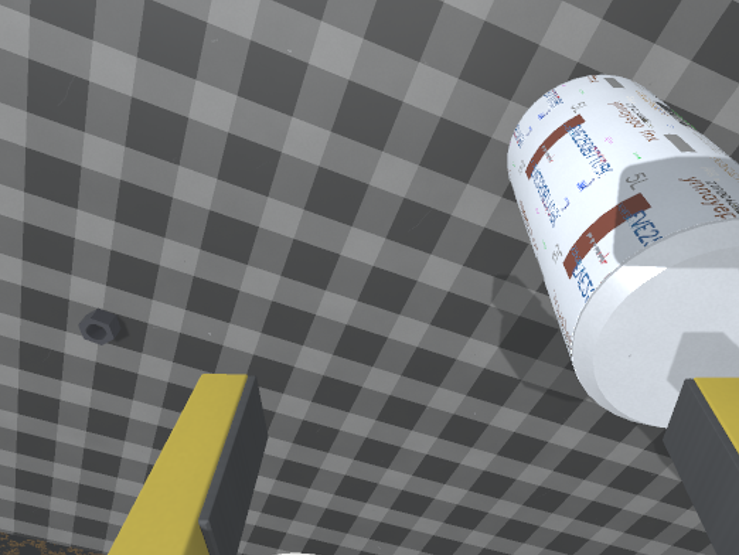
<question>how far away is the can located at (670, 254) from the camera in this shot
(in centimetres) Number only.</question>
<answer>11.6</answer>
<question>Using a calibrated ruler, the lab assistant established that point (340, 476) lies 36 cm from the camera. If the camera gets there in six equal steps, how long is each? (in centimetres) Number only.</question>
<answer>6</answer>
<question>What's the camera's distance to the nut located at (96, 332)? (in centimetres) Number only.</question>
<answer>29.5</answer>
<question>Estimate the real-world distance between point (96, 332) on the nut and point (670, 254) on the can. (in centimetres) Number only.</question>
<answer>27.6</answer>
